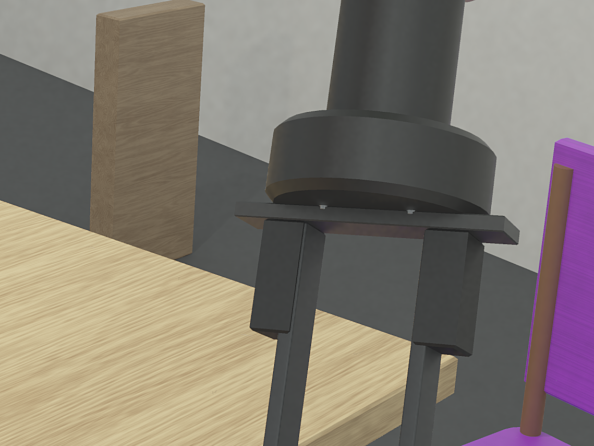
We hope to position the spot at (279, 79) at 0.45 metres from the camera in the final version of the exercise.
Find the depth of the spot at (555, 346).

approx. 2.02 metres

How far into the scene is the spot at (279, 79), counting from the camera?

approx. 4.57 metres

